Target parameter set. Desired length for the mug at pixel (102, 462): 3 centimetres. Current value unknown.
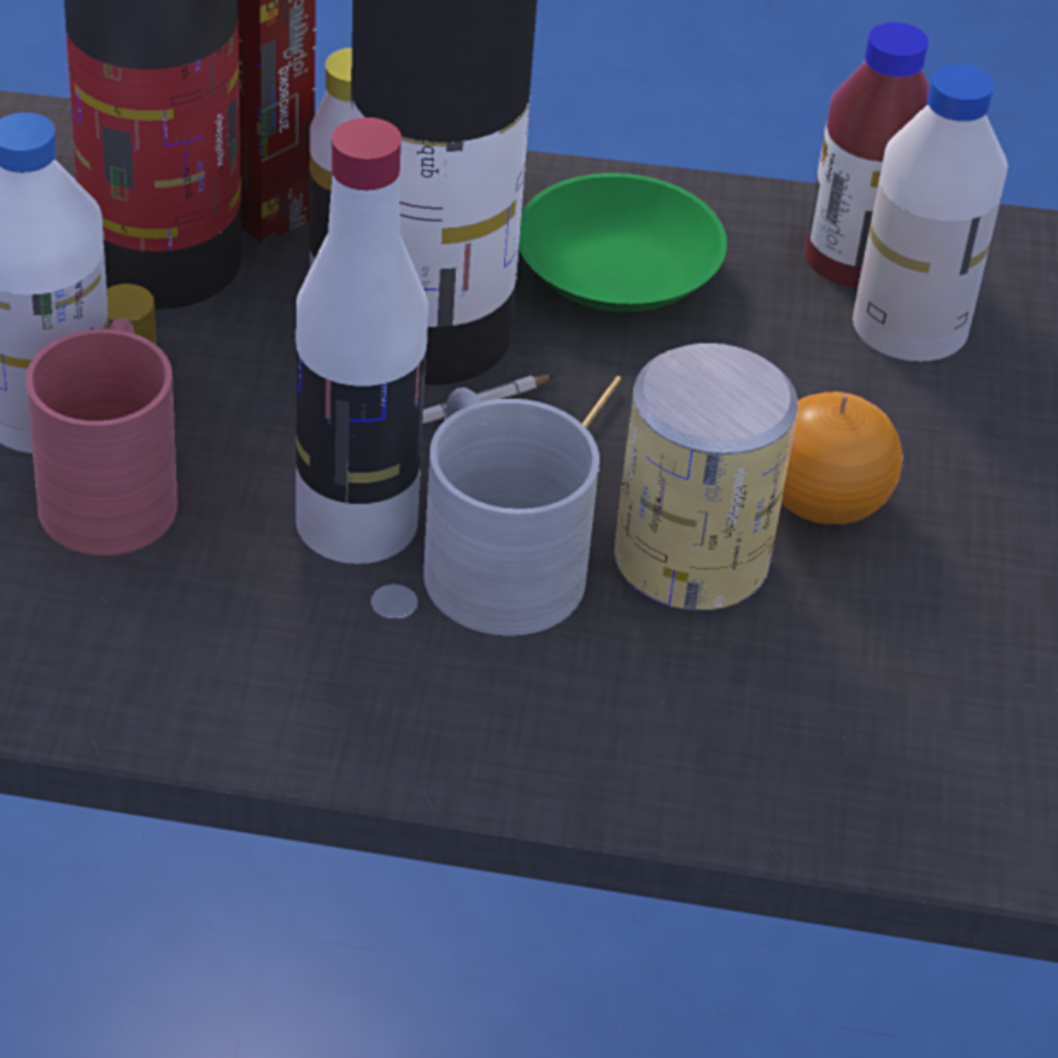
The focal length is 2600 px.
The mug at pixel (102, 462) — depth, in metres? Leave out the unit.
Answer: 1.22
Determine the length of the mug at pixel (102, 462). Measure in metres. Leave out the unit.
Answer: 0.11
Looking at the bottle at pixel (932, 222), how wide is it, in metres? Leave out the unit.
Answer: 0.06
